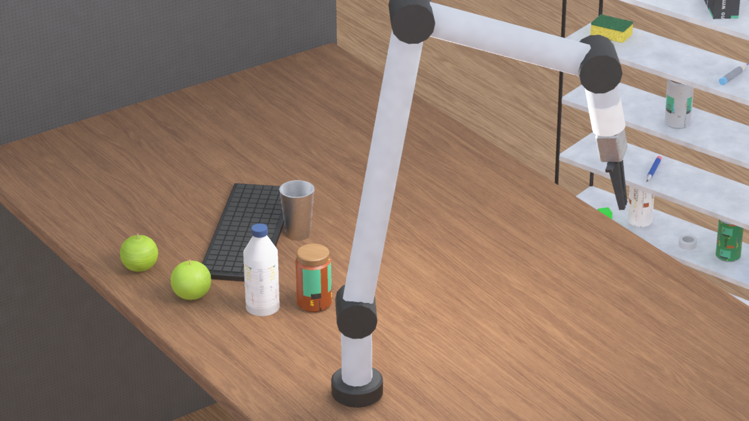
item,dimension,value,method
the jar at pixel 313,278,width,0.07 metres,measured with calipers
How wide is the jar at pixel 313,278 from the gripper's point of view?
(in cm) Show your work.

True size ≈ 7.0 cm (as stated)
There's nothing to calculate: the width is 7.0 cm.
